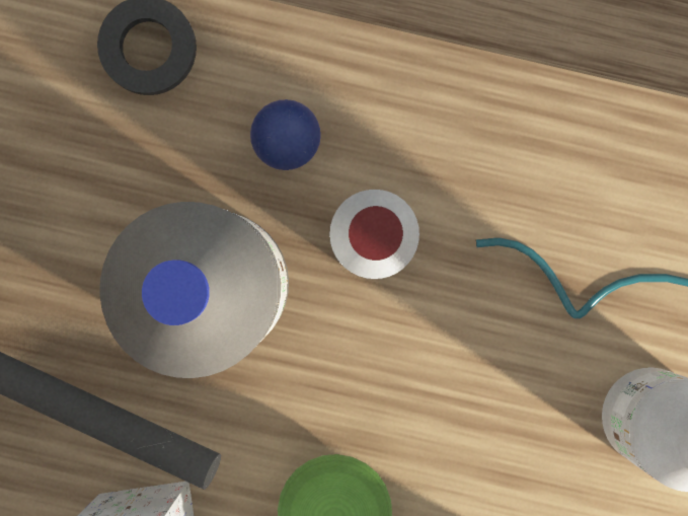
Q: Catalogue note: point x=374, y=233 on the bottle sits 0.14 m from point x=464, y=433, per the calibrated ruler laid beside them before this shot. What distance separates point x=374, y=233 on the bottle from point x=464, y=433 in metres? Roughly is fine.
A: I get 0.14 m.
